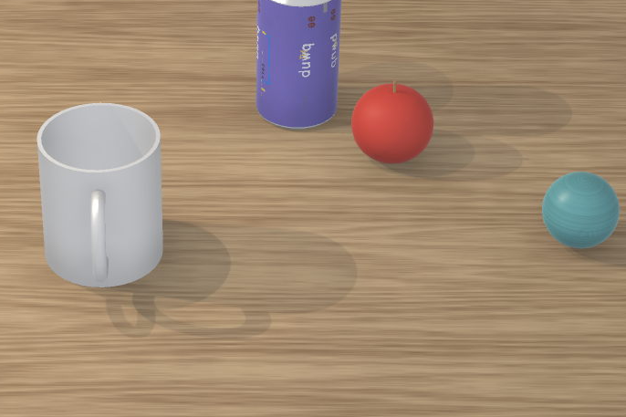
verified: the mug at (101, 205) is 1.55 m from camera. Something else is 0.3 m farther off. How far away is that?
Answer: 1.85 m.
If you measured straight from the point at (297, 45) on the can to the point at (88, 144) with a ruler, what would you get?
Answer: 0.23 m.
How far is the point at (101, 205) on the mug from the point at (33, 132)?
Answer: 0.29 m.
